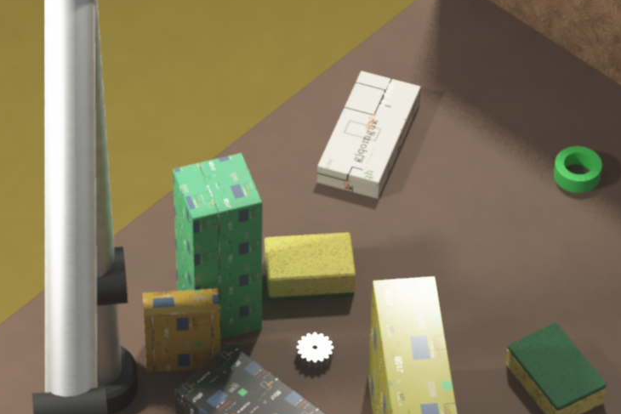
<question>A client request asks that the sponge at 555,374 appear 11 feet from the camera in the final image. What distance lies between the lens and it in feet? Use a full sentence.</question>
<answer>Relative to the camera, the sponge at 555,374 sits at a depth of 9.1 feet.</answer>
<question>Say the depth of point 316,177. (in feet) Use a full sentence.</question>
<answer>The camera is separated from point 316,177 by 9.8 feet.</answer>
